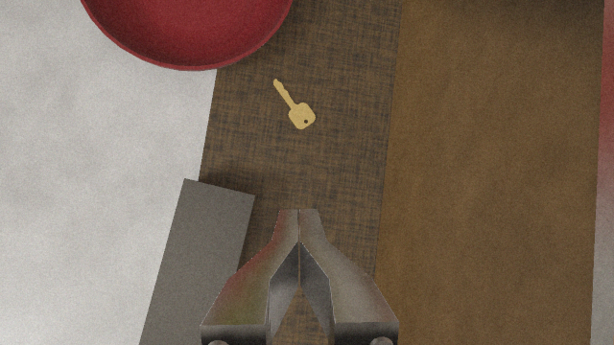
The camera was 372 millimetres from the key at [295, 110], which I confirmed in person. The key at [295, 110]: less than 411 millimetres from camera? Yes.
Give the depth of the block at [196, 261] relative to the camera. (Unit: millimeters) 301 millimetres.
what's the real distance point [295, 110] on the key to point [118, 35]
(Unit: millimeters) 146 millimetres.
